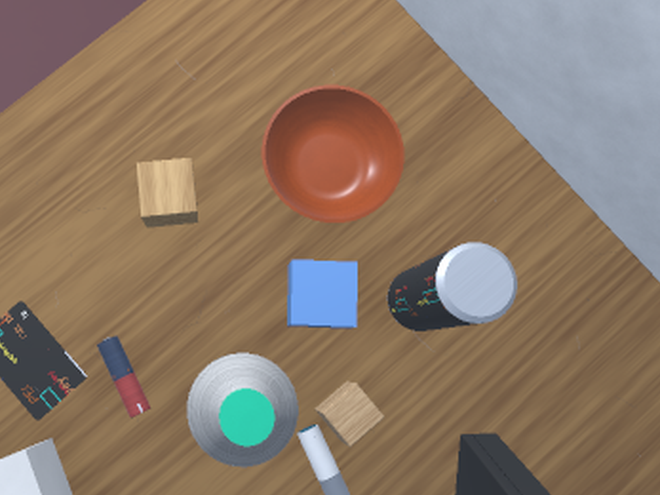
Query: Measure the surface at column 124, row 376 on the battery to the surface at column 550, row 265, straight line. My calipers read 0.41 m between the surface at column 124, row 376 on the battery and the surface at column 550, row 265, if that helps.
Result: 0.41 m
